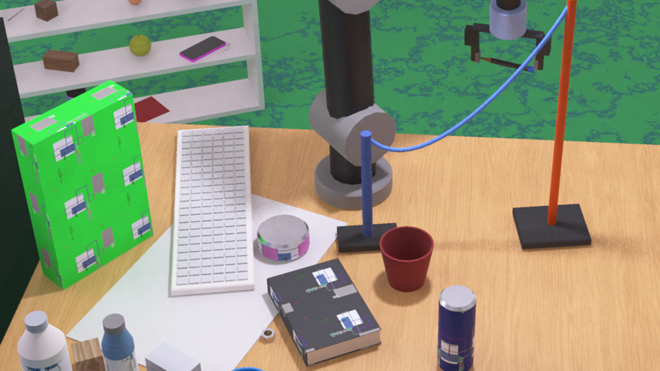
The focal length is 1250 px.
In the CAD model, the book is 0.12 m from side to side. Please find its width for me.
0.12 m
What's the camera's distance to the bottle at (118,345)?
1.64 m
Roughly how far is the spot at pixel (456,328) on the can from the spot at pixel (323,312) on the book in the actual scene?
0.22 m
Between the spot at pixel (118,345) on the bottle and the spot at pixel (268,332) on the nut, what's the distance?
0.24 m
